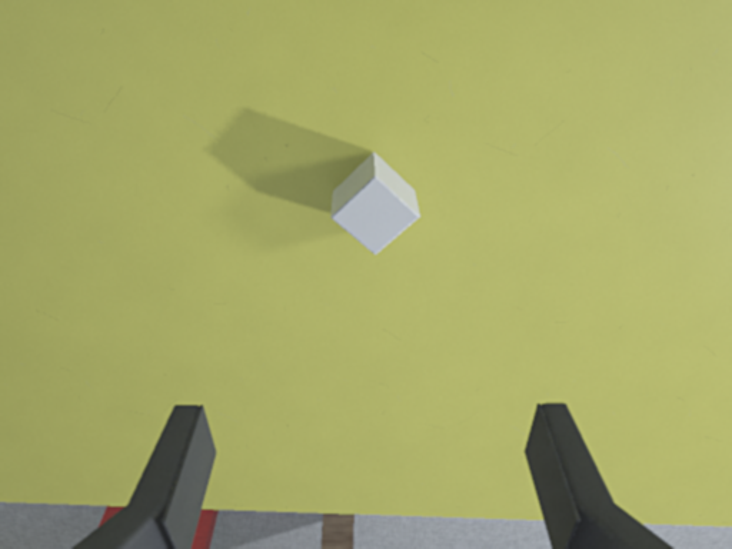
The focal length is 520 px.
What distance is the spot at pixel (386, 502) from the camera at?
15.2 inches
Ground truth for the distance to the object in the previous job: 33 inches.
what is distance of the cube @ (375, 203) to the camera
8.6 inches
